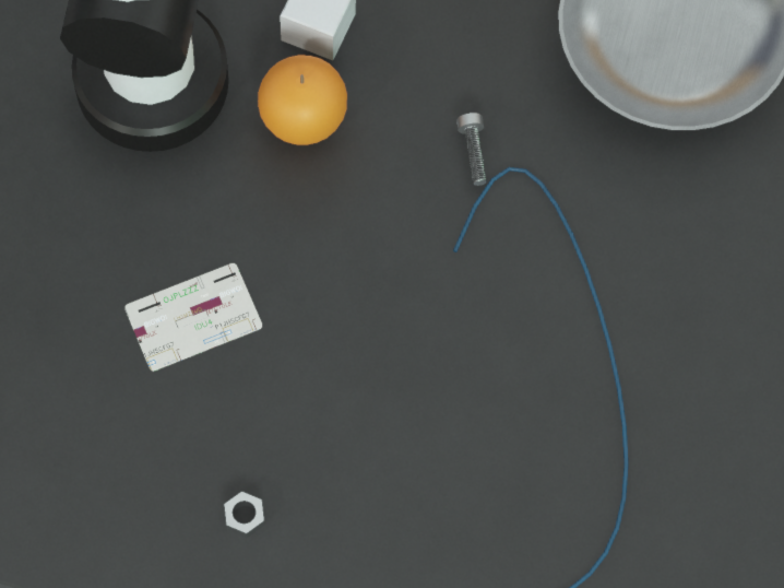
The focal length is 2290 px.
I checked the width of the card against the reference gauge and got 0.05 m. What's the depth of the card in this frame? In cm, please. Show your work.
Actual span = 5.0 cm, as given
Edges: (180, 283), (206, 349)
Span in pixels = √((206 − 180)² + (349 − 283)²) = 71 px
Depth = focal length × actual span / span in pixels = 2290 × 5.0 / 71 = 161.3 cm
